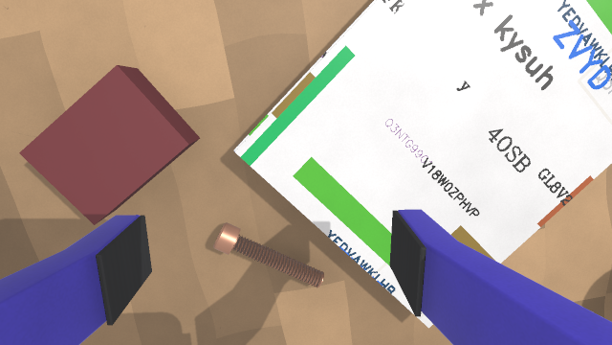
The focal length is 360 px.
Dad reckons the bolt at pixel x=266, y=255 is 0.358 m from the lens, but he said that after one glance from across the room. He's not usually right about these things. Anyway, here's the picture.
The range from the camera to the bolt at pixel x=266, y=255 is 0.201 m.
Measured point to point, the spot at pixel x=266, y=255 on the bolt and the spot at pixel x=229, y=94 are 0.09 m apart.
